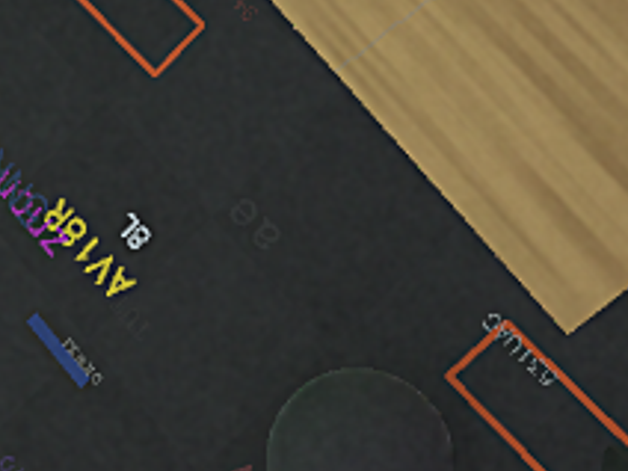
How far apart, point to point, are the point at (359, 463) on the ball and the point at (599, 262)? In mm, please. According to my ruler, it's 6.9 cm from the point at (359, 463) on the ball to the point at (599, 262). 69 mm
